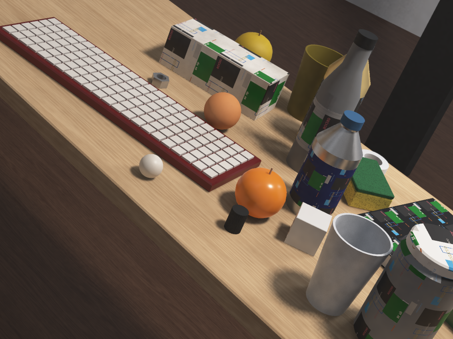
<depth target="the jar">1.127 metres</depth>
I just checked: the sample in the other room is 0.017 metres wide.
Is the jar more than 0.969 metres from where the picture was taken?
Yep
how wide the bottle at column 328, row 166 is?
~0.083 metres
